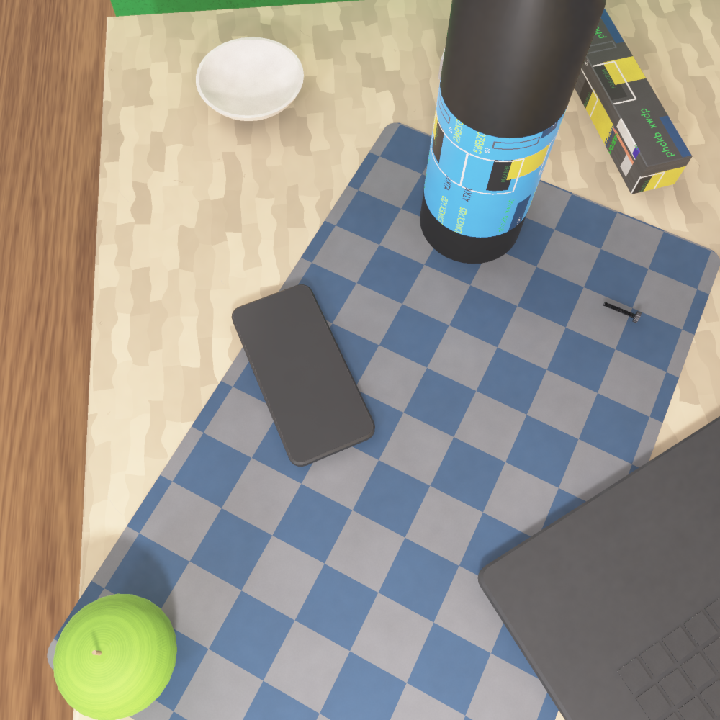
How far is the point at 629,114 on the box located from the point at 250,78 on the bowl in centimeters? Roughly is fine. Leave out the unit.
35
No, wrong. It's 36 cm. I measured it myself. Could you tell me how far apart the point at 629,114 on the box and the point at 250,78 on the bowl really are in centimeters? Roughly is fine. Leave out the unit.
36
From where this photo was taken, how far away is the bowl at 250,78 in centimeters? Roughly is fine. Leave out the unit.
71
